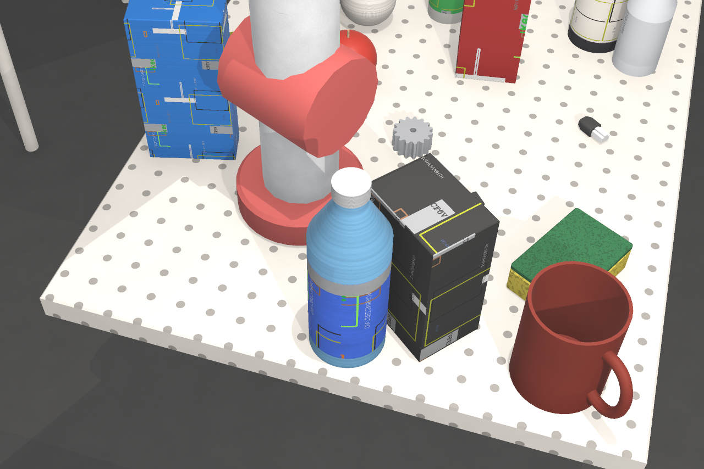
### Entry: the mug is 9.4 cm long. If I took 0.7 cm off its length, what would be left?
8.7 cm

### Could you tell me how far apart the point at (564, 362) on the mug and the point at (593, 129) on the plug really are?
approx. 25.6 cm

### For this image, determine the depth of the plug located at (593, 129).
approx. 75.2 cm

